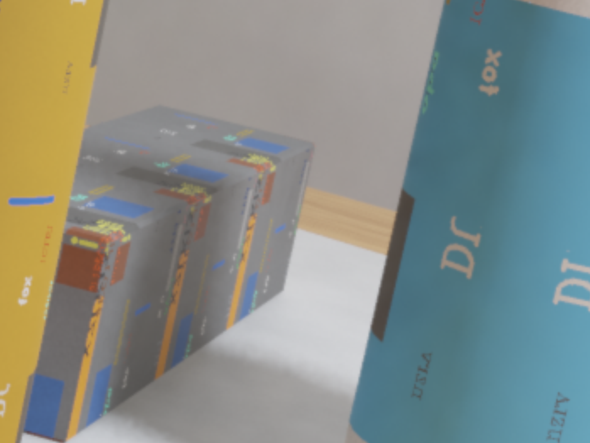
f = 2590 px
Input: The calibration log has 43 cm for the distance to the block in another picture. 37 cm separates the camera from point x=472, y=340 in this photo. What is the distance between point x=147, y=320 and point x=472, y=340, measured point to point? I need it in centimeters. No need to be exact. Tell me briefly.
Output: It comes to 8 cm.
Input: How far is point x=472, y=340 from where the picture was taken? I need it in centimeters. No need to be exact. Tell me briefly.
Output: The camera is 37 cm from point x=472, y=340.
